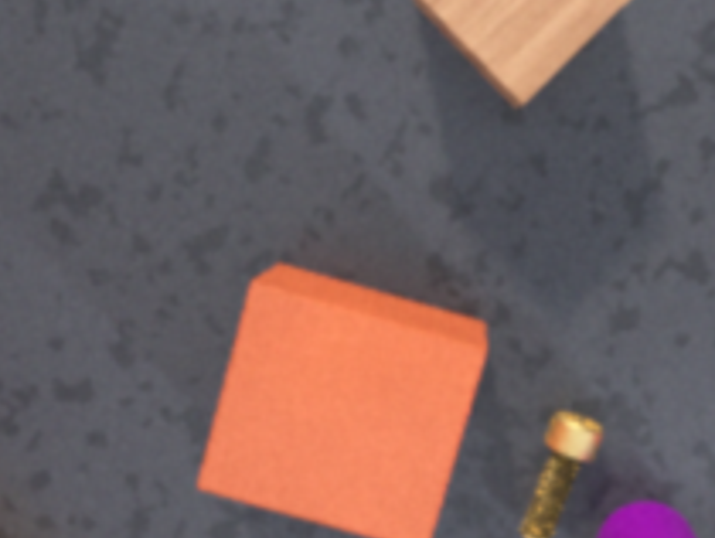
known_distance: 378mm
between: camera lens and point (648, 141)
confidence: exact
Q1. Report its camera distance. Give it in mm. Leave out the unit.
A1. 378

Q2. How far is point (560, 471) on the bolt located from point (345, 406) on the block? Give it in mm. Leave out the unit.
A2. 81

